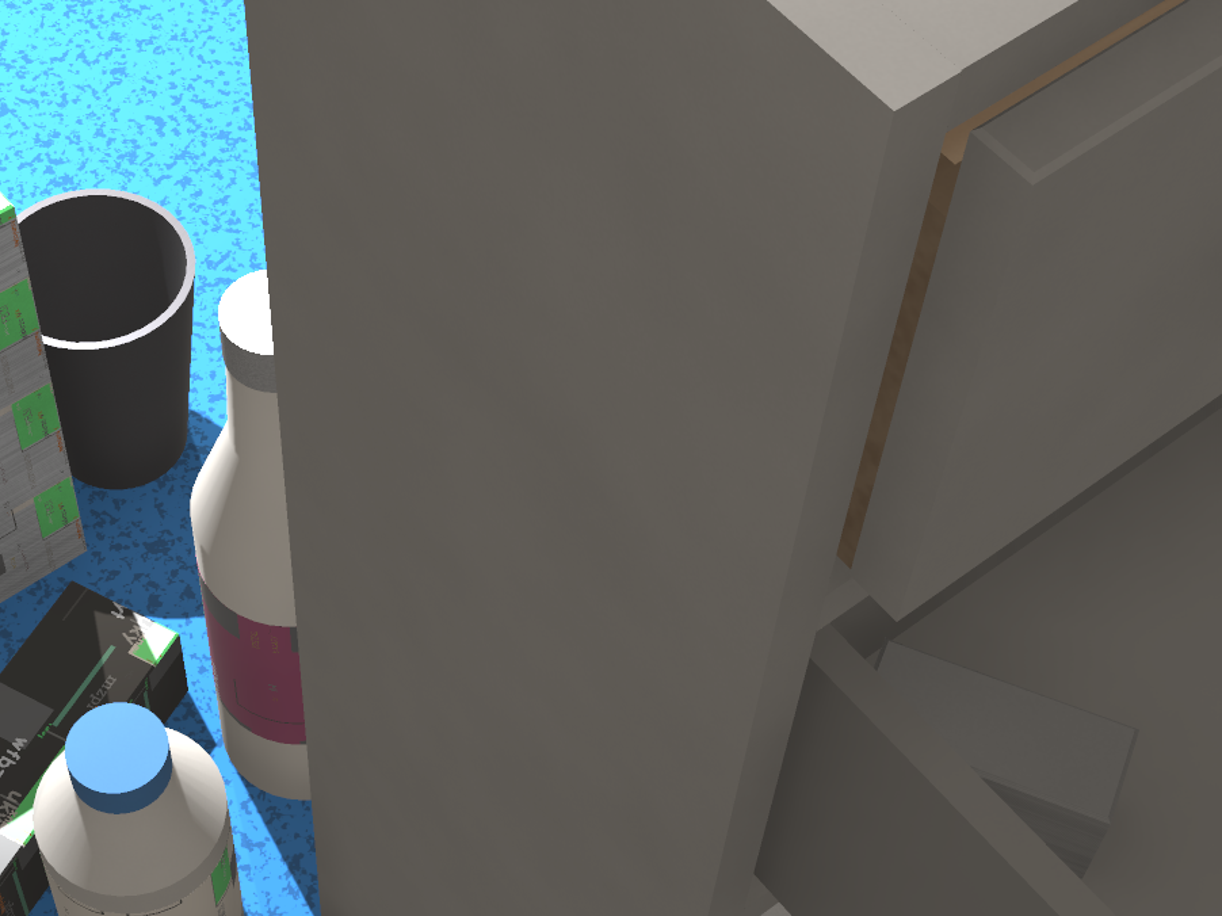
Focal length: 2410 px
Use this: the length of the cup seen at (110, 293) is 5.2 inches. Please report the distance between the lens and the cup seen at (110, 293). 41.2 inches
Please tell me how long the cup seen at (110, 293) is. 5.2 inches
